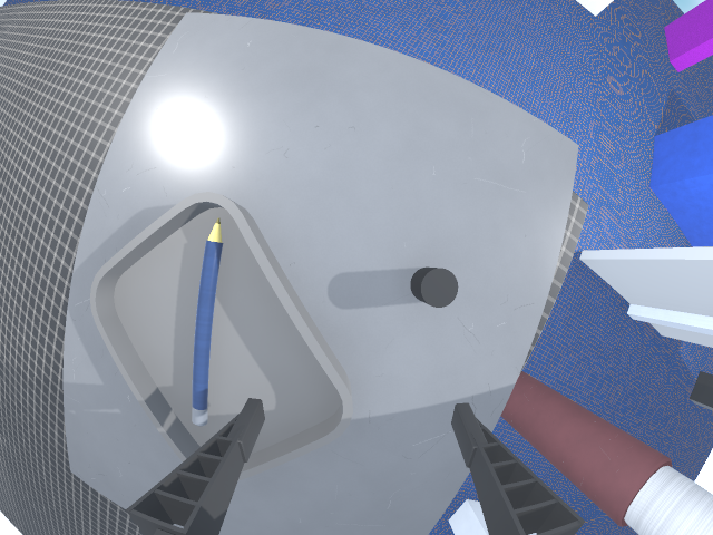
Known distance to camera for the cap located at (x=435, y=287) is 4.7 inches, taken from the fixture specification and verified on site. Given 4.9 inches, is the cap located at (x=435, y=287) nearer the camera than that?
yes
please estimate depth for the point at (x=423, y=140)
about 5.4 inches
